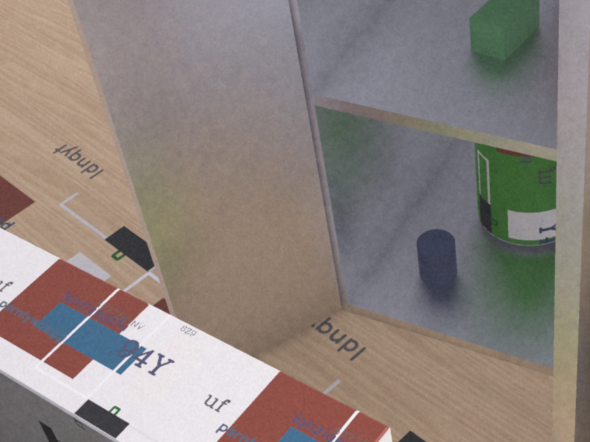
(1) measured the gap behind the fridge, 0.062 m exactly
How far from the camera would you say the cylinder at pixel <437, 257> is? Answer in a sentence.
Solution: Relative to the camera, the cylinder at pixel <437, 257> sits at a depth of 0.774 m.
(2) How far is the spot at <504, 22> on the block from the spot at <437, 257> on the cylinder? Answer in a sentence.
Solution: Taking depth into account, the spot at <504, 22> on the block and the spot at <437, 257> on the cylinder are 0.182 m apart.
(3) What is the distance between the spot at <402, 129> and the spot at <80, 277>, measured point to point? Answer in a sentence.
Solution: The straight-line distance between the spot at <402, 129> and the spot at <80, 277> is 0.382 m.
